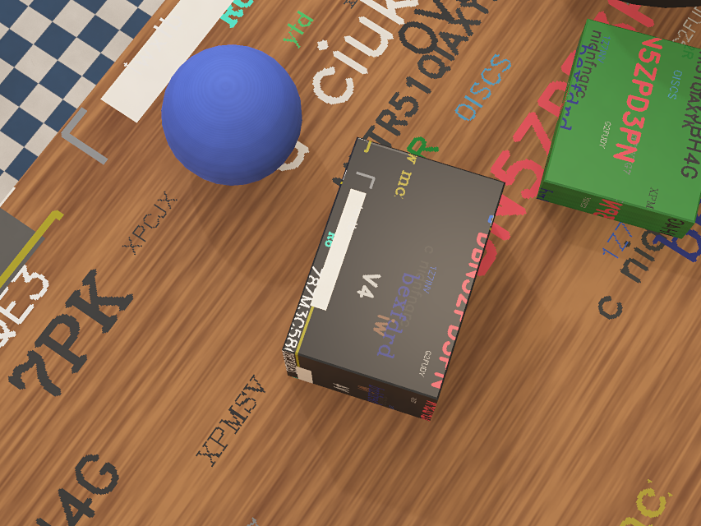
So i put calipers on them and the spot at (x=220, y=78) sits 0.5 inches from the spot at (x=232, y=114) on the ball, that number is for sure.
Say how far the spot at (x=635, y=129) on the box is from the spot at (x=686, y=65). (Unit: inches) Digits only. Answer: 1.2
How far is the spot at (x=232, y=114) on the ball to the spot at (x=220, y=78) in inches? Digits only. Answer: 0.5
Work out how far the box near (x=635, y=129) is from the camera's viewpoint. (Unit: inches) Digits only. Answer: 17.1
